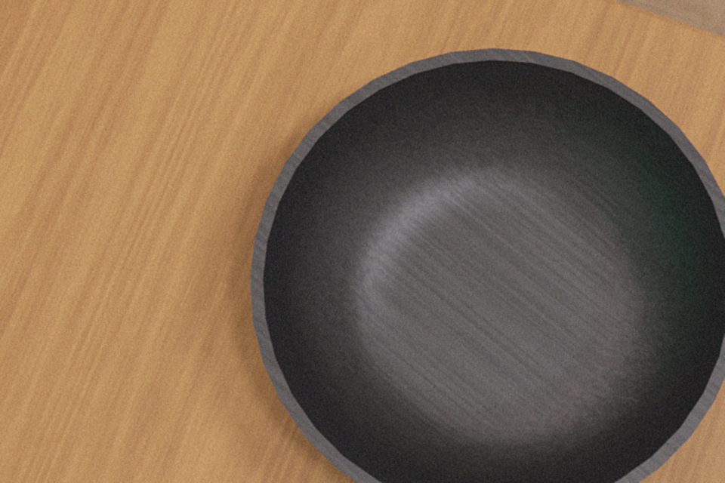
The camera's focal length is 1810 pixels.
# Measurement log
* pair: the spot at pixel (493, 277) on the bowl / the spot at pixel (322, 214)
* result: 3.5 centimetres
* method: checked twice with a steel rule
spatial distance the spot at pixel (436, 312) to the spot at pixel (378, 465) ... 3.6 centimetres
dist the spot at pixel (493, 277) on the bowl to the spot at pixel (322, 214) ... 3.5 centimetres
